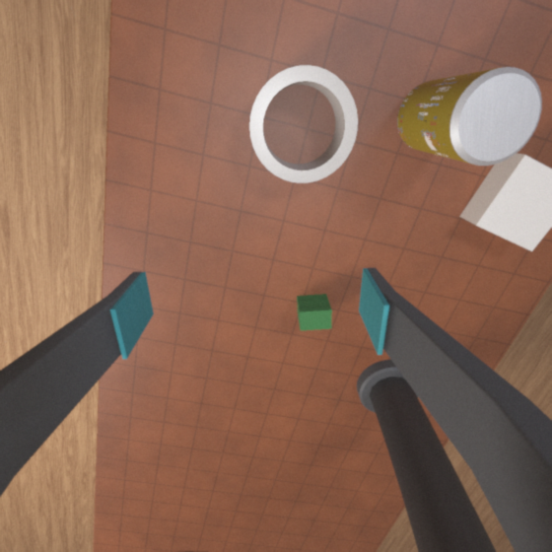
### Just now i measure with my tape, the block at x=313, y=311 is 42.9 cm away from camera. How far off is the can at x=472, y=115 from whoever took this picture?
25.9 cm

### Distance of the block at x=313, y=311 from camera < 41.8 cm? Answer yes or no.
no

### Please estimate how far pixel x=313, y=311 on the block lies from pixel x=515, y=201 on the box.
25.5 cm

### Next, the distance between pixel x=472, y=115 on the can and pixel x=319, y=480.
62.8 cm

